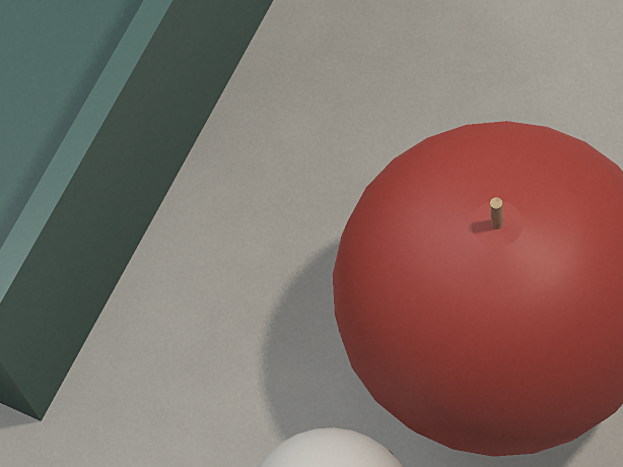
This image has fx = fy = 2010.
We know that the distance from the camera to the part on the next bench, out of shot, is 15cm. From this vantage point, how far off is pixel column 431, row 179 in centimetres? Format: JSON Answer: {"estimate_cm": 43.2}
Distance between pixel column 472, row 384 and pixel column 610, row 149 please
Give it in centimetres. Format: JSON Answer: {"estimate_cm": 10.4}
